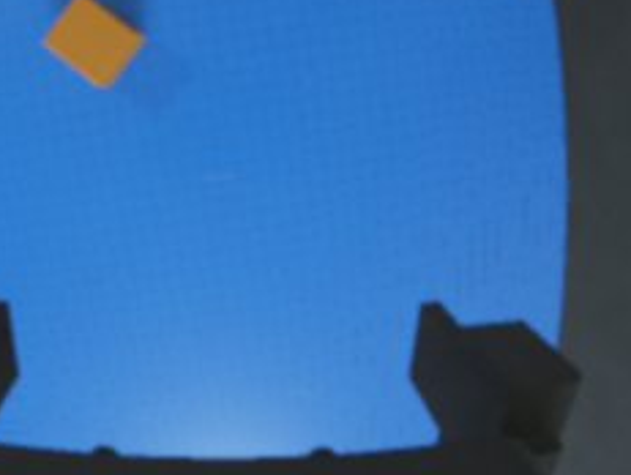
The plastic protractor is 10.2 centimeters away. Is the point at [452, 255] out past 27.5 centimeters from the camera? yes
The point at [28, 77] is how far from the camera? I'd say 26.4 centimeters.
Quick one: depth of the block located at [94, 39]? It's roughly 23.7 centimeters from the lens.
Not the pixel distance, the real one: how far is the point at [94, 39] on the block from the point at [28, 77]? ~5.9 centimeters
